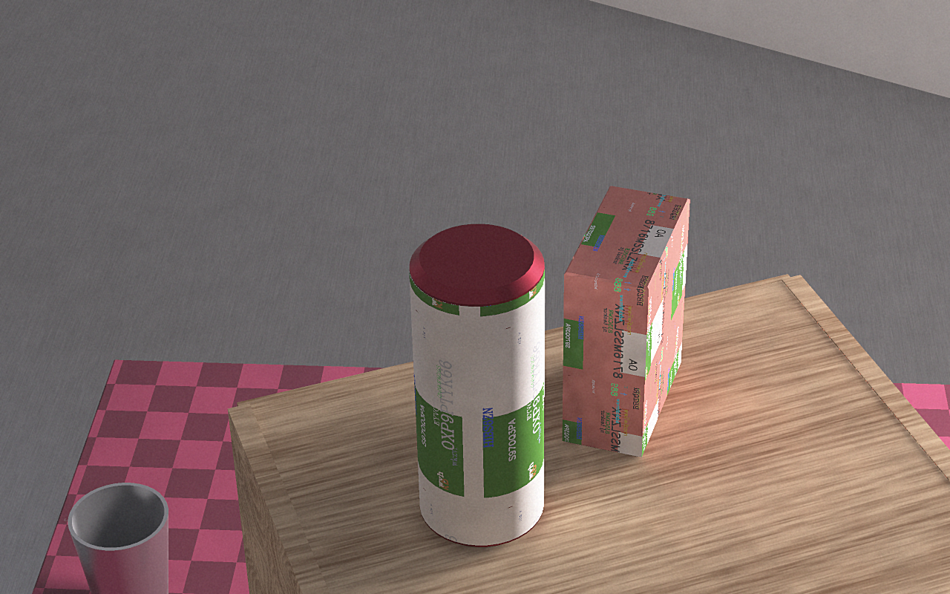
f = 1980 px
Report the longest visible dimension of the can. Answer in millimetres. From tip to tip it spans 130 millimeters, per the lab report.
130 millimeters.
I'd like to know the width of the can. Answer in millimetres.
49 millimeters.
